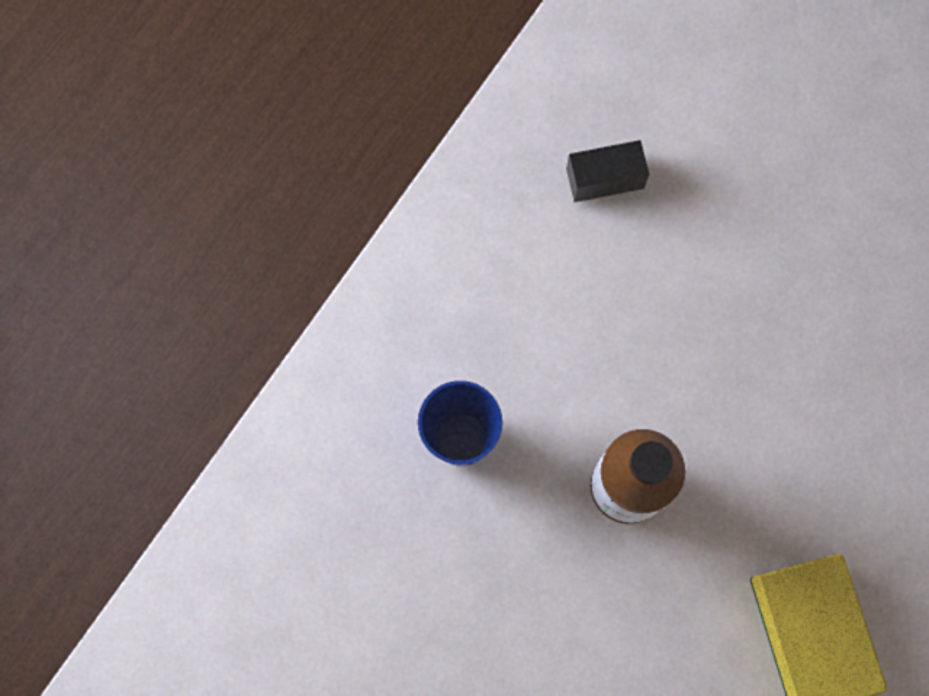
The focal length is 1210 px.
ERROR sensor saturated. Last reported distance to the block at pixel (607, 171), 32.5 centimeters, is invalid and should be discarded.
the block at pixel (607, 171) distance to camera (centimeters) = 105.2
